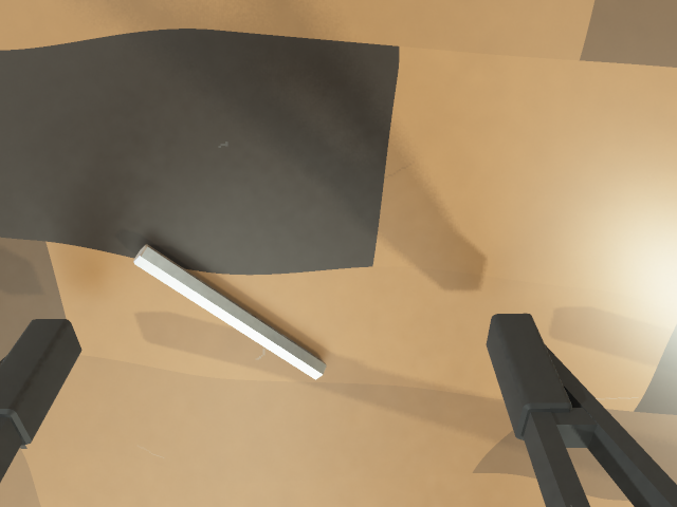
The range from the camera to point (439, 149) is 0.075 meters.
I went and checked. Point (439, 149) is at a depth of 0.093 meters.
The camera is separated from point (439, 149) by 0.093 meters.
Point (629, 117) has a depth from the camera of 0.09 meters.
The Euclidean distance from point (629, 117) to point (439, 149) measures 0.032 meters.
